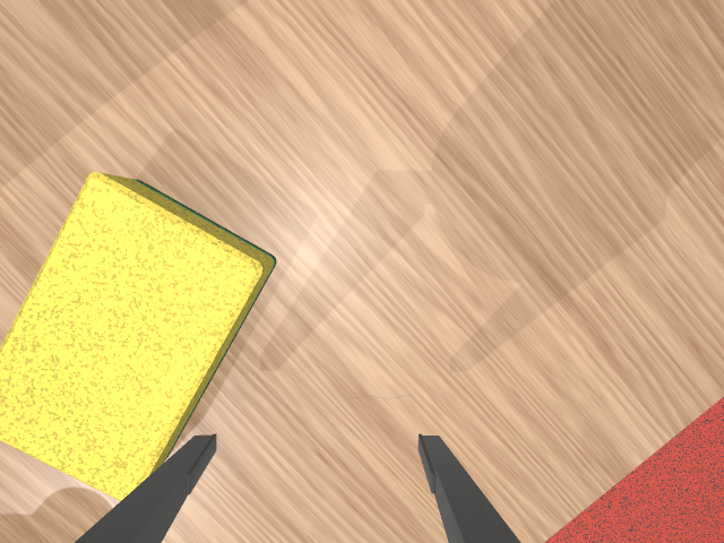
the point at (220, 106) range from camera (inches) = 7
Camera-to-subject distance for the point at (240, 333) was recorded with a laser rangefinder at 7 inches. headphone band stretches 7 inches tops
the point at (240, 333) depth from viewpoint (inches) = 7
